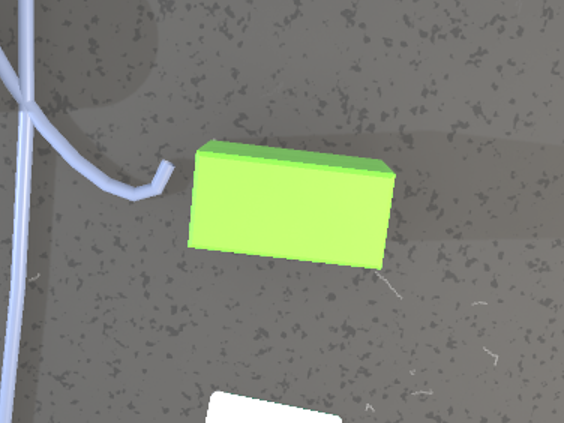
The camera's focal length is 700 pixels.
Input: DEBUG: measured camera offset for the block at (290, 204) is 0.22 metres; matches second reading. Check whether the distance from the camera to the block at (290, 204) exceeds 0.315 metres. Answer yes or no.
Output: No
